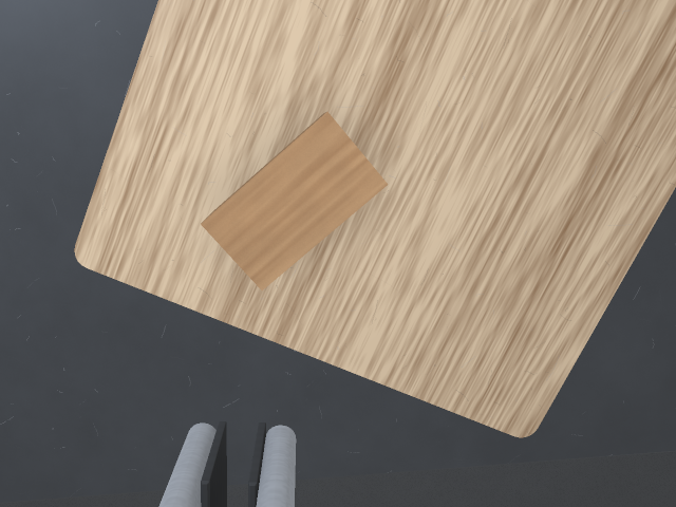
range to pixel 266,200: 328 mm.
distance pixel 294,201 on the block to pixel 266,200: 16 mm.
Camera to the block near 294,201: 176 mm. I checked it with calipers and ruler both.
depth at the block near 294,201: 176 mm.
